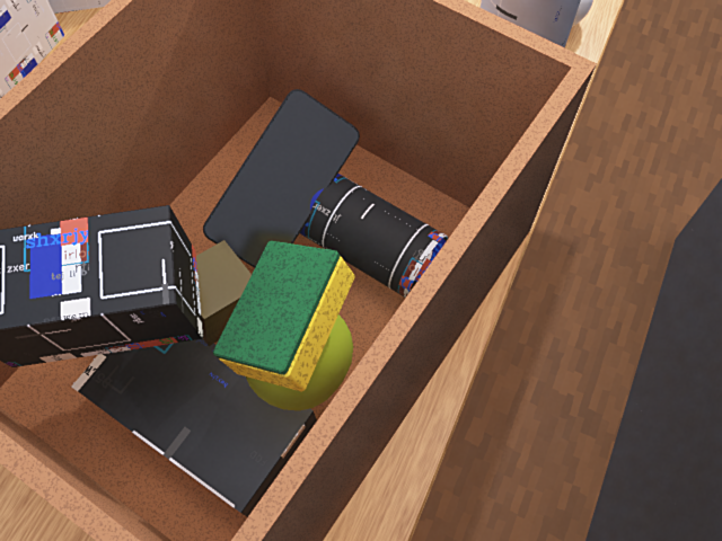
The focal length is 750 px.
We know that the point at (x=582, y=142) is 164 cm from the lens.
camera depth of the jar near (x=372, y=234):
62 cm
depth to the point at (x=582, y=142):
164 cm
